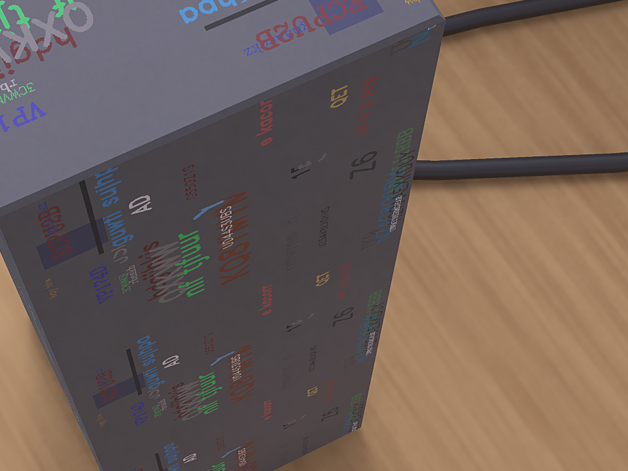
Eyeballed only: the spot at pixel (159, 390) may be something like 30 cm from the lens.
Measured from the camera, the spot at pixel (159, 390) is 27.1 cm away.
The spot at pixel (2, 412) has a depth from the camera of 37.5 cm.
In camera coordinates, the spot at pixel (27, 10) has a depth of 19.3 cm.
